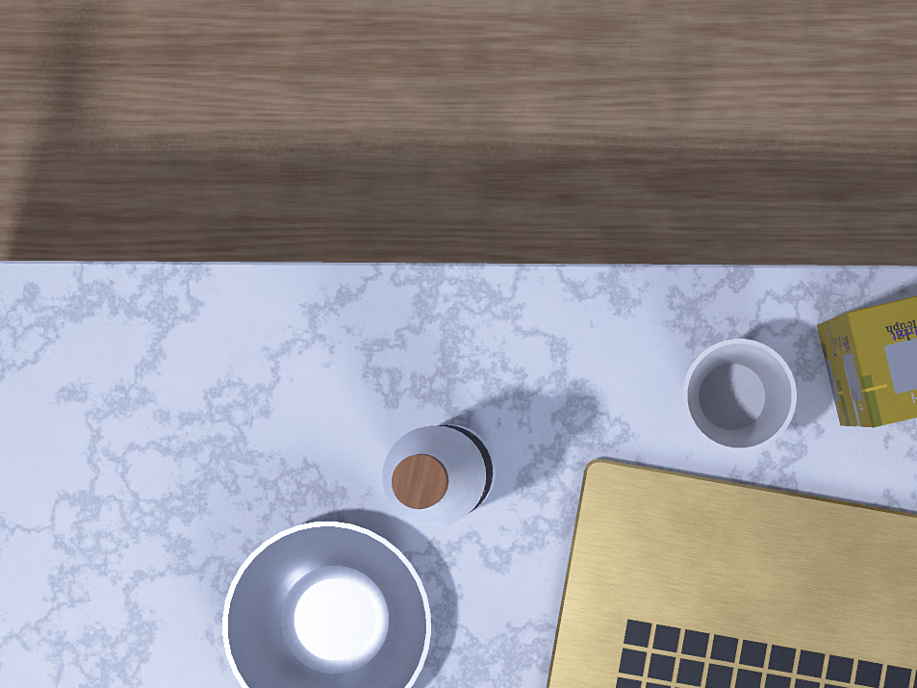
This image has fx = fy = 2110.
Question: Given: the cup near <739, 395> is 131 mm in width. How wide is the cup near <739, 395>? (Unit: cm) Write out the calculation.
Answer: Actual size ≈ 13.1 cm (given)
No estimate is needed, so the answer is 13.1 cm.
